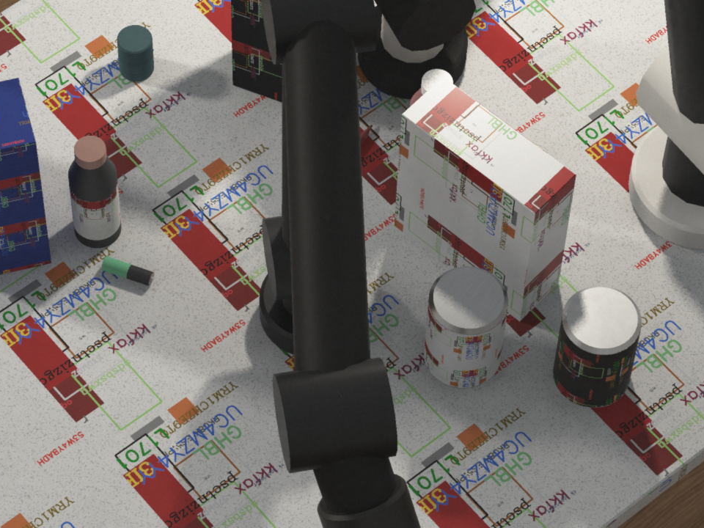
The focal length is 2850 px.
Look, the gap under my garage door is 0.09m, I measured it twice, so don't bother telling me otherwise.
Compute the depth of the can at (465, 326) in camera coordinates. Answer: The camera is 2.63m from the can at (465, 326).
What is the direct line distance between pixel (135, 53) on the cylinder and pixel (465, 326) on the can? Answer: About 0.48m, straight-line.
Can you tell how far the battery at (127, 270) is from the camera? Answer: It's 2.77m away.
